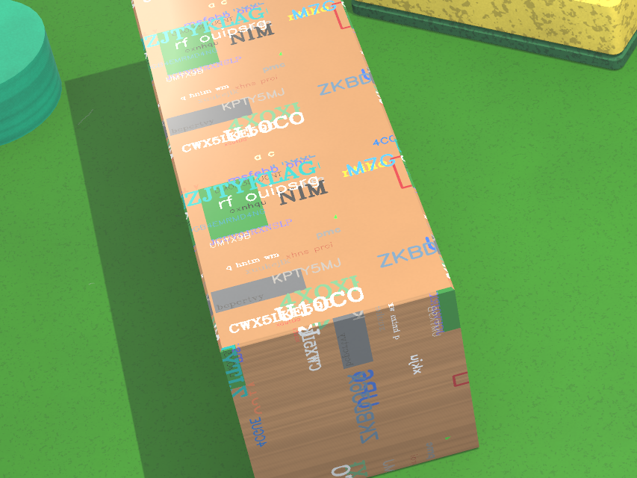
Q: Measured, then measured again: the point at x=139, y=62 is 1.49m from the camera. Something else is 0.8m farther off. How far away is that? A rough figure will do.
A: 2.29m
